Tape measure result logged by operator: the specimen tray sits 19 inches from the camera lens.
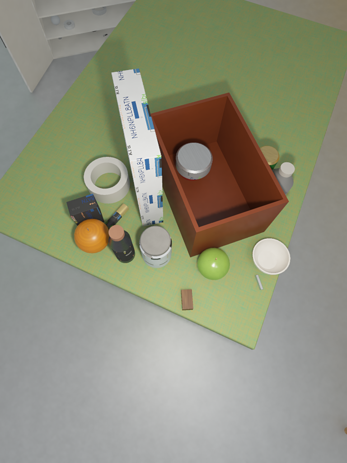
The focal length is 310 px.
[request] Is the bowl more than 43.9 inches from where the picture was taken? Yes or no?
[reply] no
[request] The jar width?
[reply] around 2.6 inches
